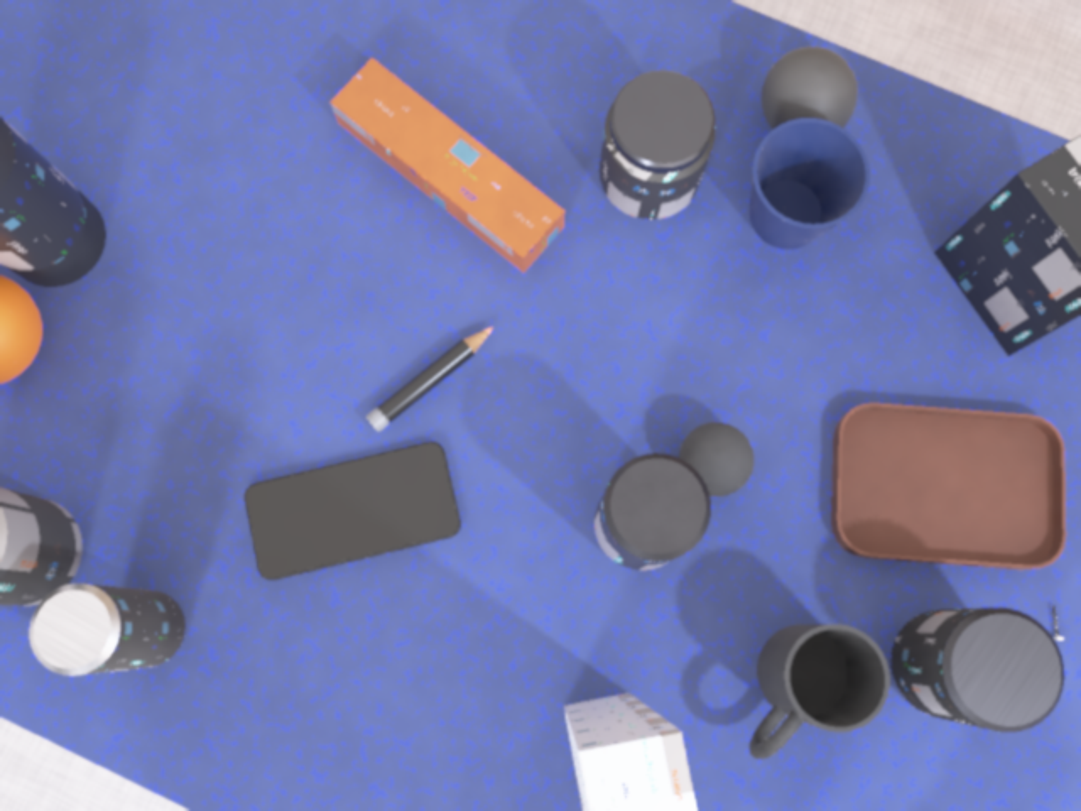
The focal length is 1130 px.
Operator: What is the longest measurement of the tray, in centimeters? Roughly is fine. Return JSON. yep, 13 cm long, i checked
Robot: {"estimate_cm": 13}
